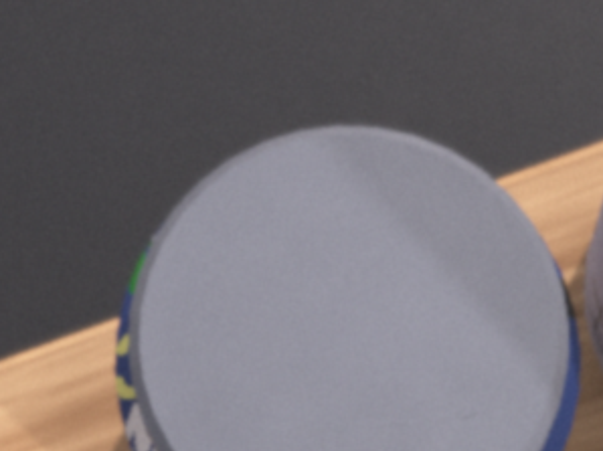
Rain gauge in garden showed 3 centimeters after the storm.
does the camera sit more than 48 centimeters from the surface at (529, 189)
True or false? True.
